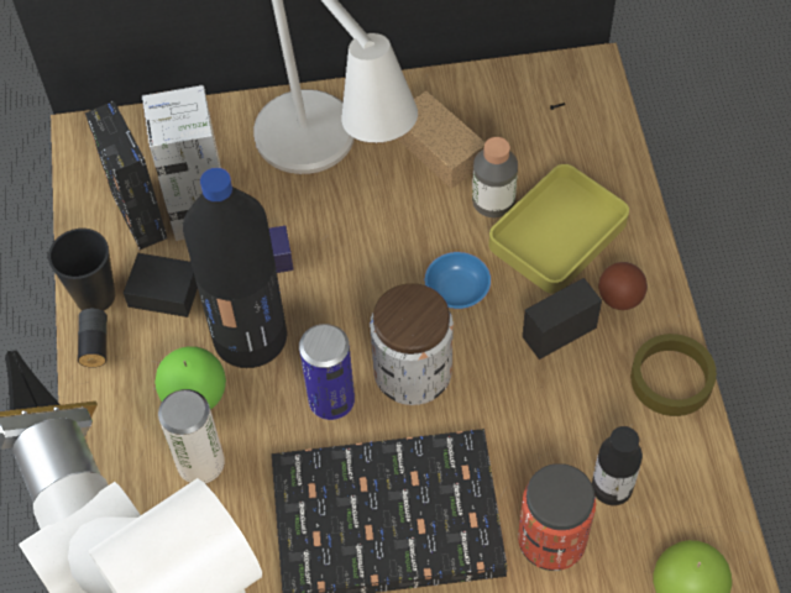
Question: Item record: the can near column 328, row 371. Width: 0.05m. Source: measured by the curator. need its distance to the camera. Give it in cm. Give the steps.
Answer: Actual size: about 5.0 cm (your figure)
Edges: (304, 374), (351, 369)
Apparent size = sqrt((351 - 304)^2 + (374 - 369)^2) = 47 px
Focal length: about 1440 px
Depth = focal length * actual size / apparent size = 1440 * 5.0 / 47 = 153.2 cm
